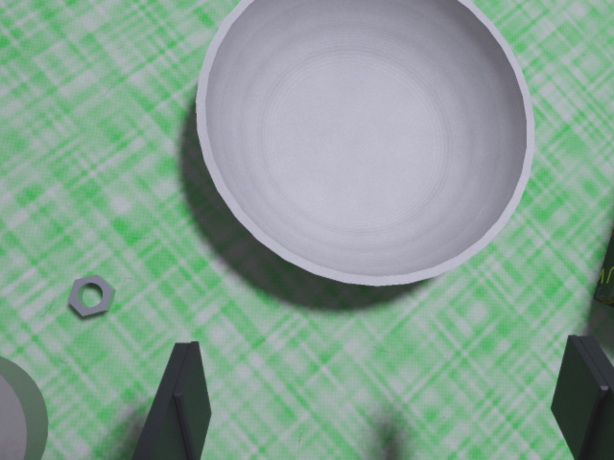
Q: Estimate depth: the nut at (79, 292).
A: about 18.7 cm
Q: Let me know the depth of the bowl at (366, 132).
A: about 21.2 cm
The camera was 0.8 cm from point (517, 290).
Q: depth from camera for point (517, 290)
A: About 21.3 cm, going by the photo. Is 0.8 cm a typo?
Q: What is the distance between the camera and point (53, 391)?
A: about 18.5 cm
